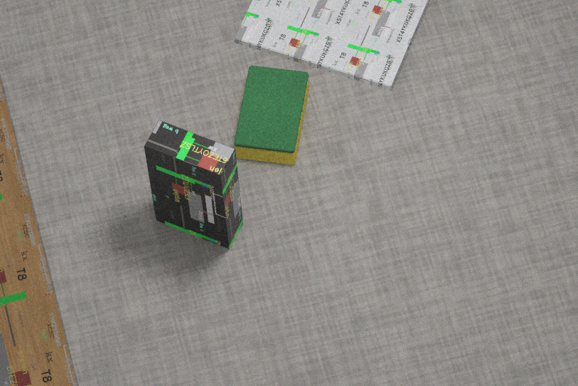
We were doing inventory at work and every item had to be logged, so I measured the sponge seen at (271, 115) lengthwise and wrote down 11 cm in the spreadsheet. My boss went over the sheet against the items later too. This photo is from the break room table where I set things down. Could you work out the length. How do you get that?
True span = 11.0 cm (from the question)
So the length is 11.0 cm.
